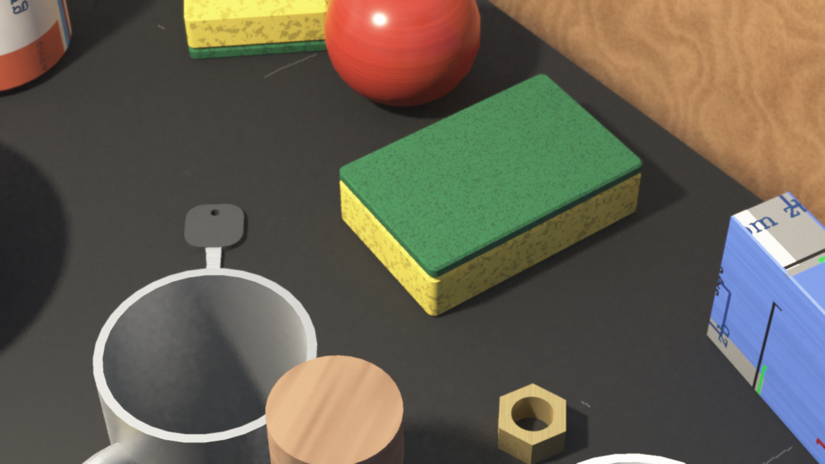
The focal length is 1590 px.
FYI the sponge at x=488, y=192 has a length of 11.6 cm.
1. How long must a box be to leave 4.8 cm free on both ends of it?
21.2 cm
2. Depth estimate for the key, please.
approximately 69.2 cm
